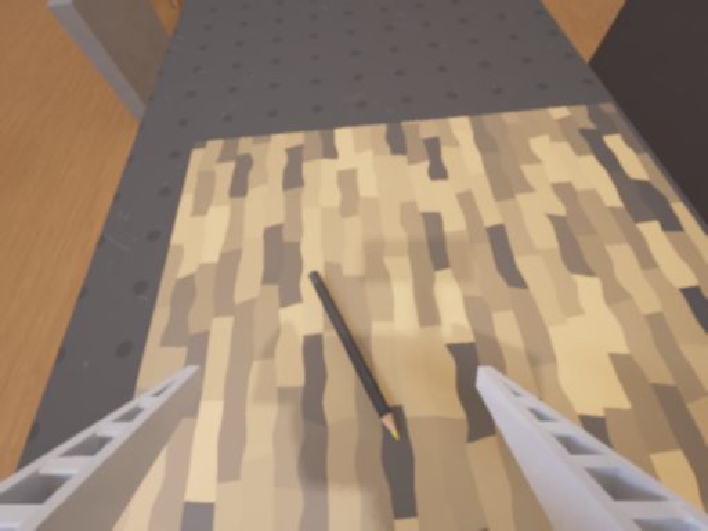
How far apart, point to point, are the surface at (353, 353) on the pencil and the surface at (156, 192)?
Roughly 23.9 centimetres in a straight line.
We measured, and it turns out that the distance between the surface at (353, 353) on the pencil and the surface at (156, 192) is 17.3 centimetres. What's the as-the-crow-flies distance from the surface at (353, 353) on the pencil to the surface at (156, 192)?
No need to estimate: it's 17.3 centimetres.
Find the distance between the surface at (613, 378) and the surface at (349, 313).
Straight line: 12.6 centimetres.
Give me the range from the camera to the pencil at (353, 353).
The camera is 14.5 centimetres from the pencil at (353, 353).
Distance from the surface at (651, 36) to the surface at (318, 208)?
45.6 centimetres
